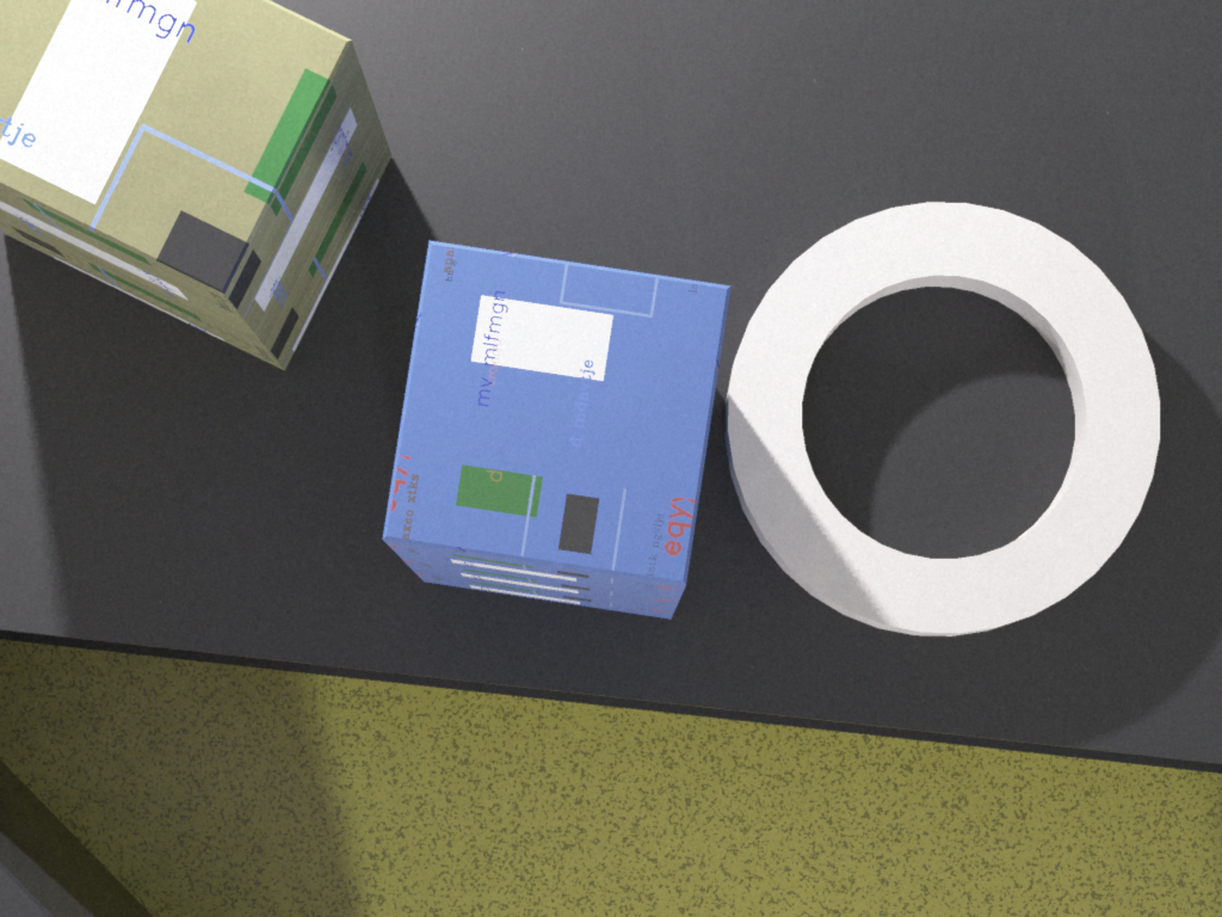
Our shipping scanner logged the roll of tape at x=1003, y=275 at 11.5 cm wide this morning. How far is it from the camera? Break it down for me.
Actual size ≈ 11.5 cm (given)
Opposite edges: (726, 419), (1159, 419)
Apparent size = 1159 - 726 = 433 px
Focal length ≈ 3820 px
Distance from the camera = focal length · actual size / apparent size = 3820 · 11.5 / 433 = 101.5 cm
